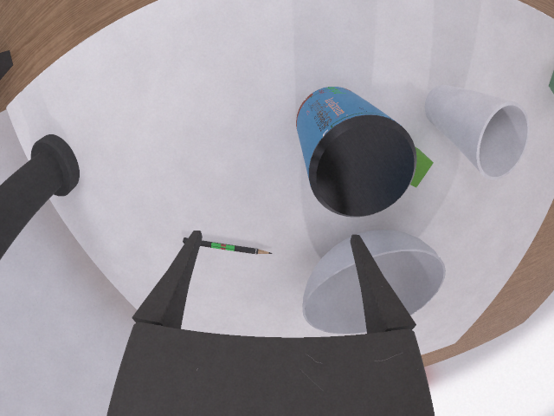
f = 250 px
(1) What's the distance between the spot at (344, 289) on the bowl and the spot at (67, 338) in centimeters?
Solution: Around 53.2 cm.
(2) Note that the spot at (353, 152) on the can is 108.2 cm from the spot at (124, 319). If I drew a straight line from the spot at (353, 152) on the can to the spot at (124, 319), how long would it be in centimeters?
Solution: 108.2 cm.
